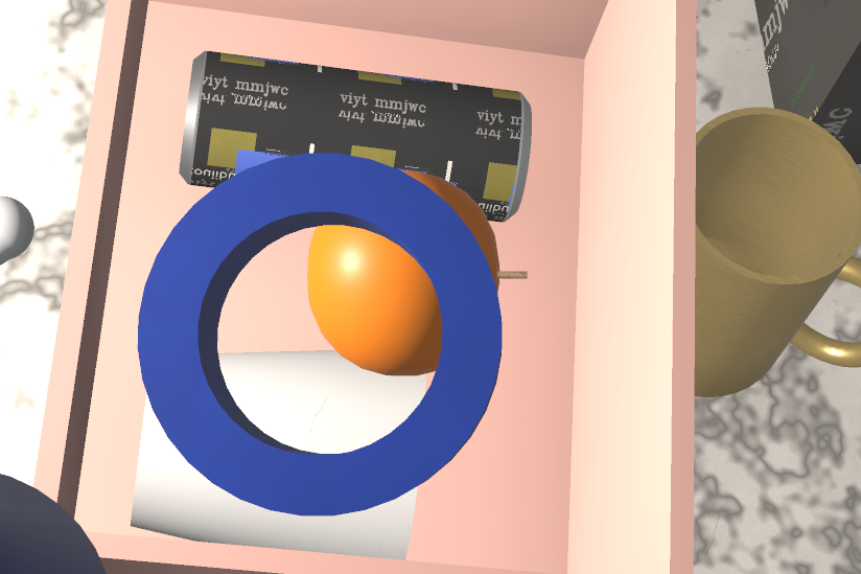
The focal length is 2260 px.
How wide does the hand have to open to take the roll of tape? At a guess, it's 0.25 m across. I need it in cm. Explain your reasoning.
Depth ≈ 70.6 cm
Edge pixels: (138, 334), (501, 334)
Span in the image = 501 - 138 = 363 px
True span = depth × span in the image / focal length = 70.6 × 363 / 2260 = 11.3 cm
